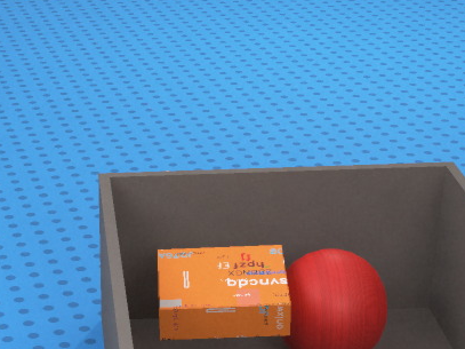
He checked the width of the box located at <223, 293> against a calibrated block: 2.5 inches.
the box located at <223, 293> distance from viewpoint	24.4 inches
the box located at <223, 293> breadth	2.5 inches
